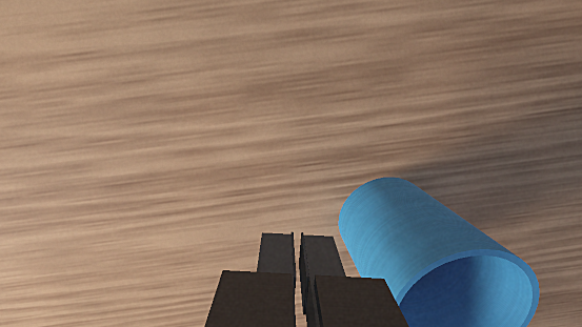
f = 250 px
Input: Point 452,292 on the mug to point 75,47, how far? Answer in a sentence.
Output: My estimate is 26.1 centimetres.
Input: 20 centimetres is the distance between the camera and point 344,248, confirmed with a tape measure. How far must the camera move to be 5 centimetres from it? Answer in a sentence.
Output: That would be 15 centimetres.
